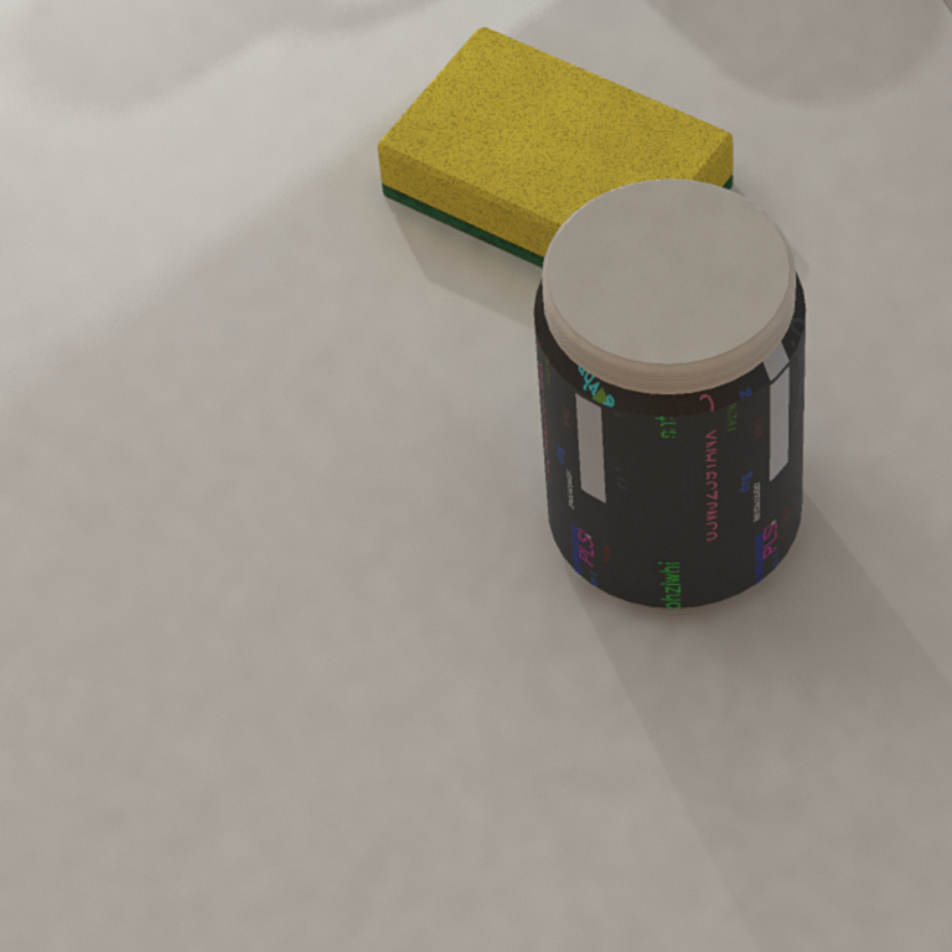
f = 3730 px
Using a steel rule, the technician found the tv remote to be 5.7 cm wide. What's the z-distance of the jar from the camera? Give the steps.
Real size: about 8.7 cm
Endpoints: (539, 393), (803, 393)
Apparent size = 803 - 539 = 264 px
Depth = focal length * real size / apparent size = 3730 * 8.7 / 264 = 122.9 cm
